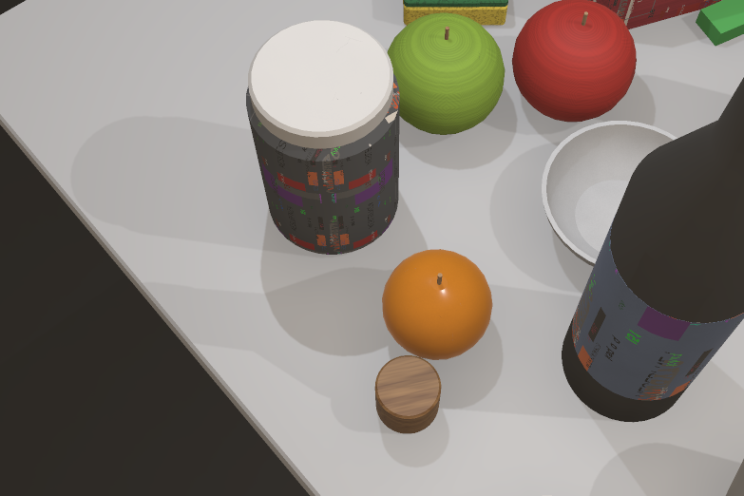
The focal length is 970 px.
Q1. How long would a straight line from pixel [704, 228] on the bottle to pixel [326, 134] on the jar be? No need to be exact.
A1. 20 cm

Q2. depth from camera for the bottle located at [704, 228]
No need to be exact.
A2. 39 cm

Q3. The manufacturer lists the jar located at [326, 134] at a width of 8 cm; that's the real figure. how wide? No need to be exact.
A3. 8 cm

